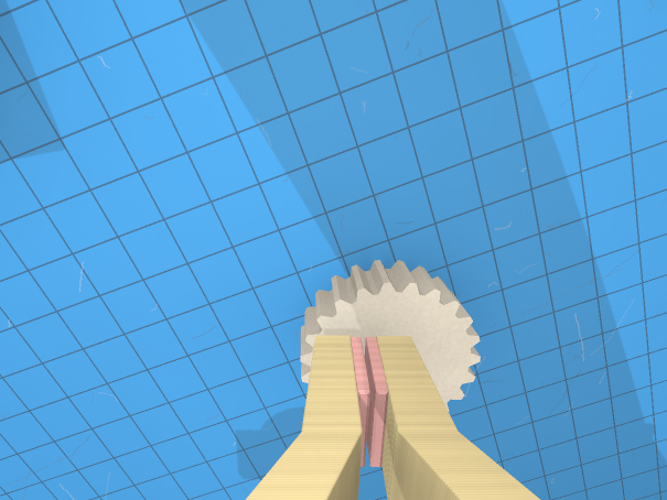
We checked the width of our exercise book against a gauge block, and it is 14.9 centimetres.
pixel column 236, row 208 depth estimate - 9.6 centimetres.
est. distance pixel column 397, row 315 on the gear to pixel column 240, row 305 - 4.1 centimetres.
